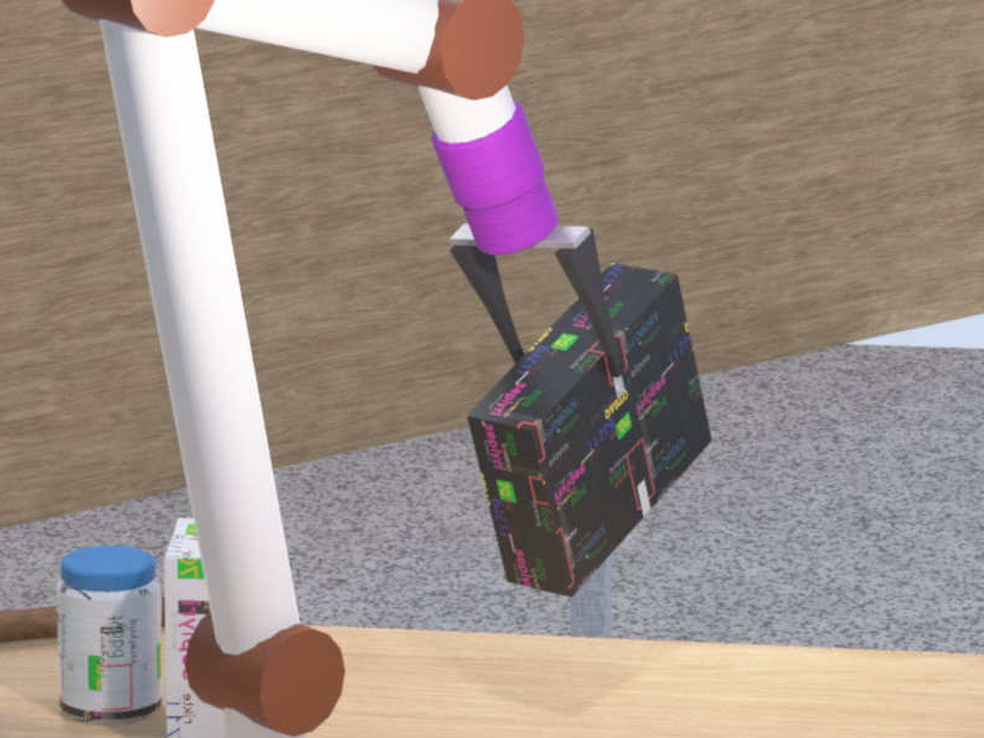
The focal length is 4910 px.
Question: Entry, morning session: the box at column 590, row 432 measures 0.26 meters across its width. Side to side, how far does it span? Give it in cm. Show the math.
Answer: Physical size = 26.0 cm, as given
Answer: 26.0 cm
